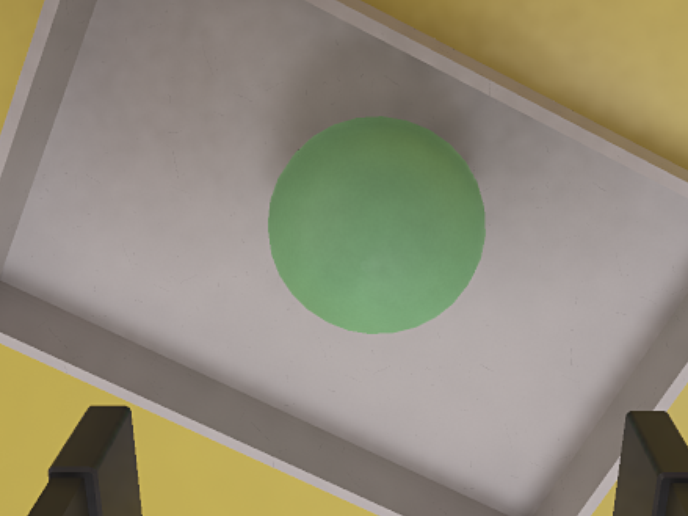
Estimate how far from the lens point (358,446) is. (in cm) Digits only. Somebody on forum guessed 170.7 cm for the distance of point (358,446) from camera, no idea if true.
23.7

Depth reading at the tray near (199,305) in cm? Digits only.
22.6

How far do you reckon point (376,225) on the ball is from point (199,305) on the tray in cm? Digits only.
8.4

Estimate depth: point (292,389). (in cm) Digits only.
23.3

